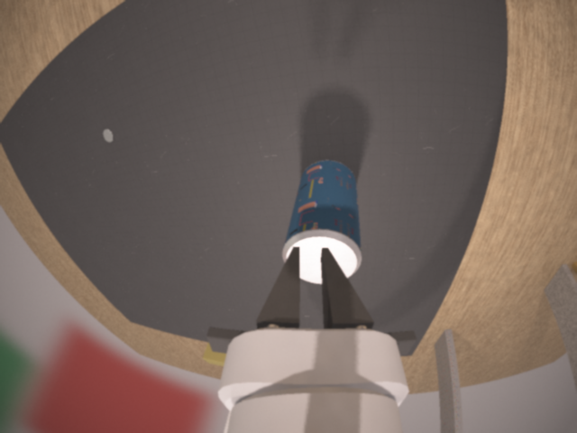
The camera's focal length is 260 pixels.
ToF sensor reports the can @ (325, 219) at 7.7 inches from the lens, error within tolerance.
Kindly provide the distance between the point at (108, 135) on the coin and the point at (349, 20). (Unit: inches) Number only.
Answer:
13.5
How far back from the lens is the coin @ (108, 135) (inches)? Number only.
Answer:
11.6
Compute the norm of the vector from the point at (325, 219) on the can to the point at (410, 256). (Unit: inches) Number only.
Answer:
8.8
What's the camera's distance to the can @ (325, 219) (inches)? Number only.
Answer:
7.7
